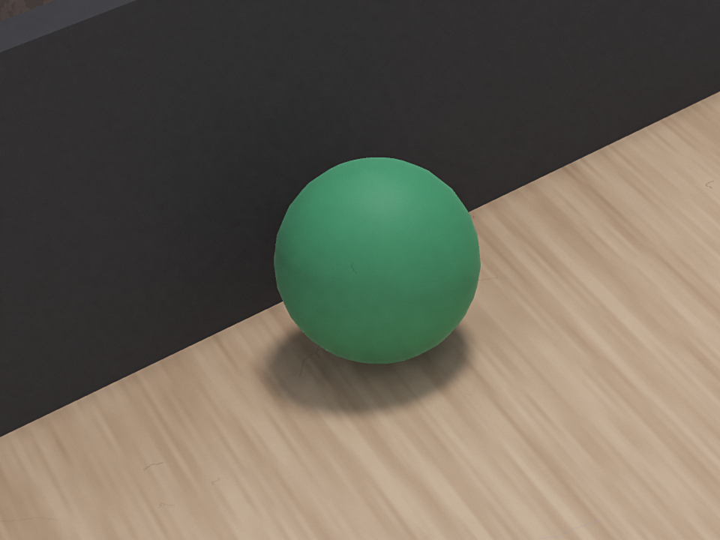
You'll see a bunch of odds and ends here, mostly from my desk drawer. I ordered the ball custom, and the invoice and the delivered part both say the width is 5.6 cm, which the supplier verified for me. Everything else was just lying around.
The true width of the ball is 5.6 cm.
